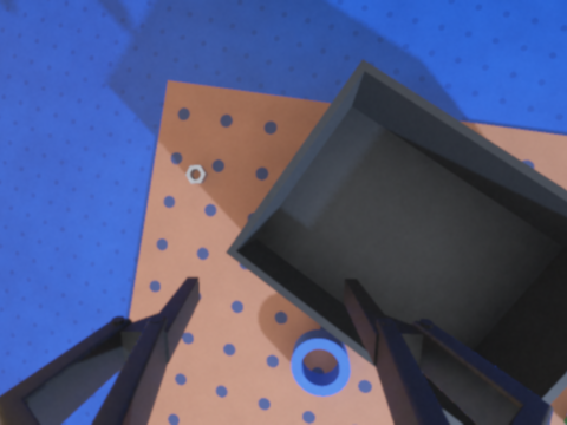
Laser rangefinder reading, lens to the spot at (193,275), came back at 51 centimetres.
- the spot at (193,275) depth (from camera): 51 centimetres
